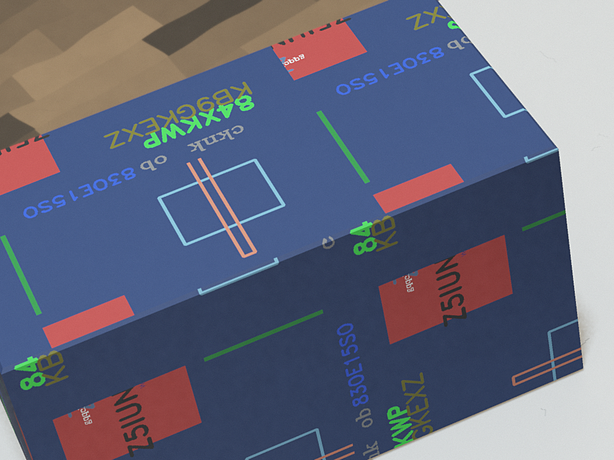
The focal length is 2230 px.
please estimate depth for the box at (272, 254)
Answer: 469 mm
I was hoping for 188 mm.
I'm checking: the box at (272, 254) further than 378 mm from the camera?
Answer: Yep
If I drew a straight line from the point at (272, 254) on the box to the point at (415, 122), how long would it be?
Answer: 49 mm
